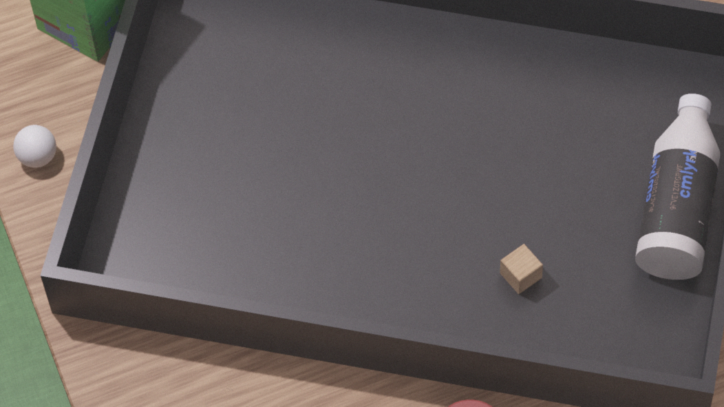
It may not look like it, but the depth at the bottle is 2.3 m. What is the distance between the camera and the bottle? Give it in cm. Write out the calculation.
Depth ≈ 230.0 cm (your figure)
No estimate is needed, so the answer is 230.0 cm.
